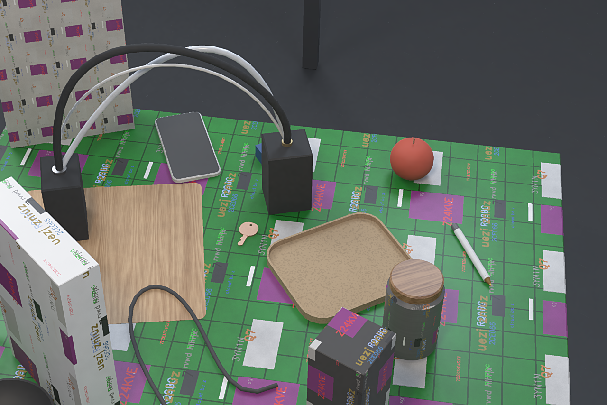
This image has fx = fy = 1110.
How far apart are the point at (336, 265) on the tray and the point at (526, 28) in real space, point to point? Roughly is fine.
About 198 cm, straight-line.
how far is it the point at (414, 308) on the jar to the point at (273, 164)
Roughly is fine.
My estimate is 33 cm.
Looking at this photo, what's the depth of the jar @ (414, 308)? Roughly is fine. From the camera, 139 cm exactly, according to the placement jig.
That's 139 cm.
